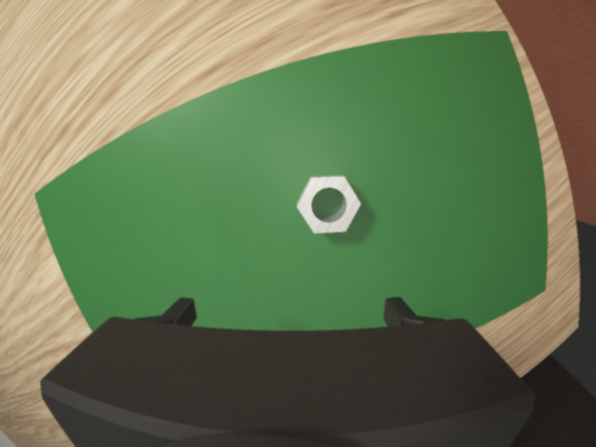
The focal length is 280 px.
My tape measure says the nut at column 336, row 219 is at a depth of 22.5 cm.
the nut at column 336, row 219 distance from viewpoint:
22.5 cm
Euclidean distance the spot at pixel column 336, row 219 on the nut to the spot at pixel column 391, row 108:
10.9 cm
